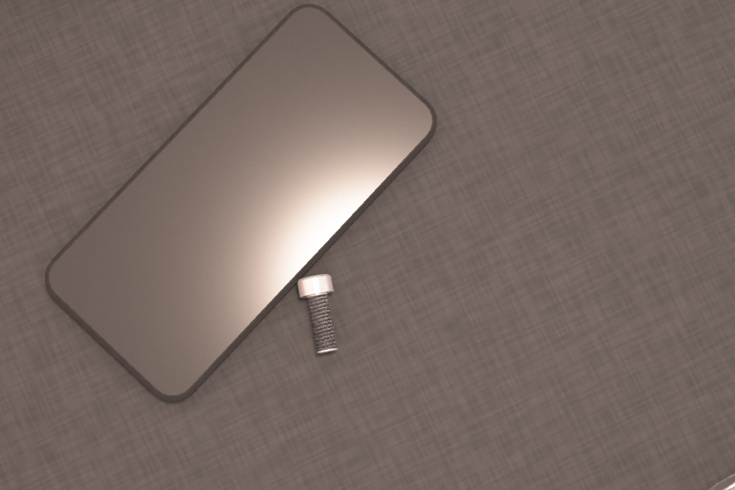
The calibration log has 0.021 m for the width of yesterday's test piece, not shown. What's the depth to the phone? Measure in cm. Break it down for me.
Actual size ≈ 7.0 cm
Endpoints: (172, 135), (311, 267)
Size in pixels = √((311 - 172)² + (267 - 135)²) = 192 px
Focal length ≈ 1360 px
Distance = focal length · actual size / size in pixels = 1360 · 7.0 / 192 = 49.6 cm
